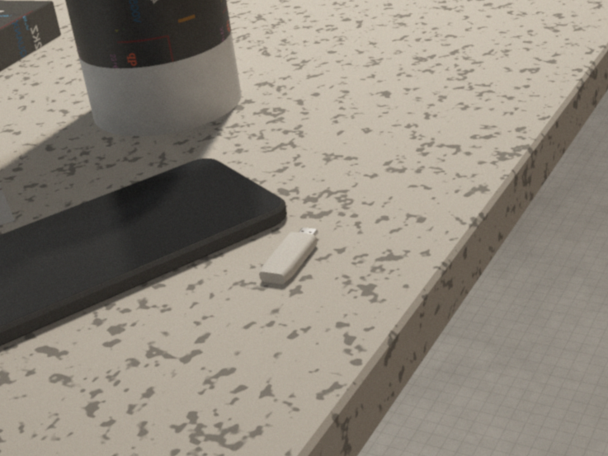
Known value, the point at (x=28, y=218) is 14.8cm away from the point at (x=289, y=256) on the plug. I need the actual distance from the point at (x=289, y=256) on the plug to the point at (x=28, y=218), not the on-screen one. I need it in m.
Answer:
0.148 m.
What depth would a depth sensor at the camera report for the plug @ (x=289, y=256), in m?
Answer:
Roughly 0.426 m.
